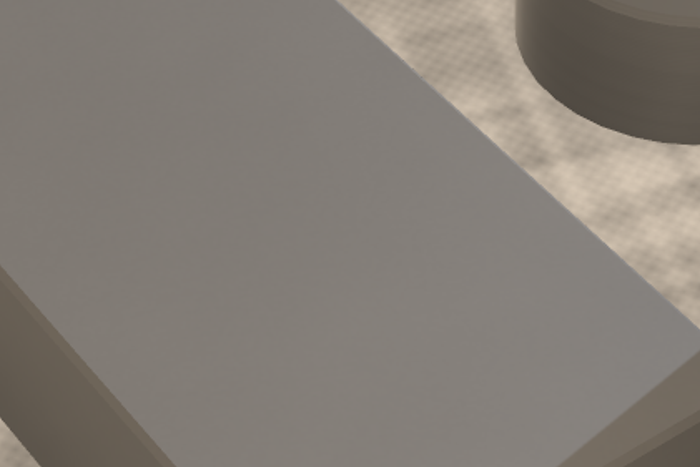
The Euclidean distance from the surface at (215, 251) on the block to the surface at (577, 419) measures 5 centimeters.
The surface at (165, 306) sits 32.9 centimeters from the camera.
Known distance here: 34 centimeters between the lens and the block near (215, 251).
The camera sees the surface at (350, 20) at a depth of 36.9 centimeters.
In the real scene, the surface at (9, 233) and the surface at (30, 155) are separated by 1.4 centimeters, point to point.
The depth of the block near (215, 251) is 34 centimeters.
